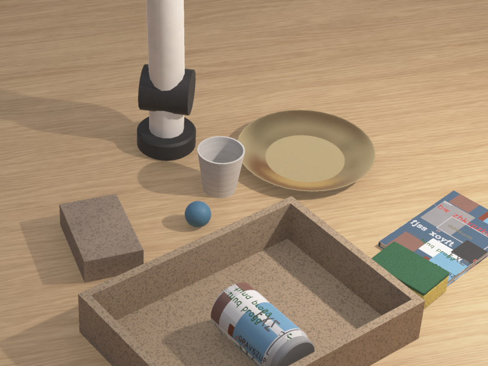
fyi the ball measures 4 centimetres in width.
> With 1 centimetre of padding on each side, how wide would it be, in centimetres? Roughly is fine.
6 centimetres
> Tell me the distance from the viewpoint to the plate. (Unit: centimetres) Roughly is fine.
224 centimetres
